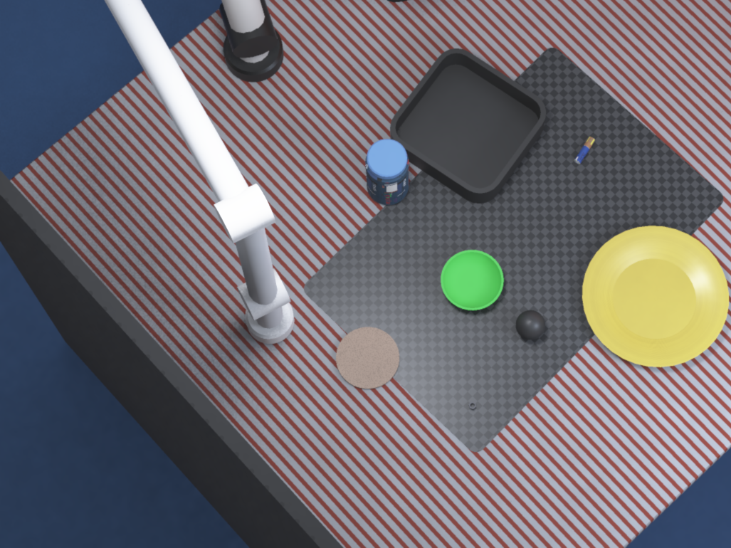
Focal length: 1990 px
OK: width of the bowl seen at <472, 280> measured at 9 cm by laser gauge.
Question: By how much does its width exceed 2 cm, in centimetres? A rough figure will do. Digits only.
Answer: 7

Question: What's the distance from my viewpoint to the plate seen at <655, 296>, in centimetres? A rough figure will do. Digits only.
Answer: 290

